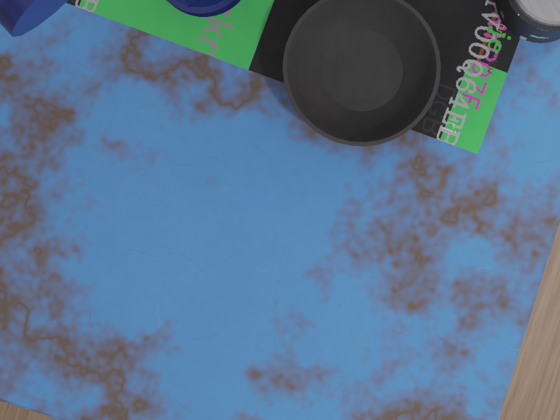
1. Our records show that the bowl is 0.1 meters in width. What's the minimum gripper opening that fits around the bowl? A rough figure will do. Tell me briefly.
No need to estimate: it's 0.1 meters.
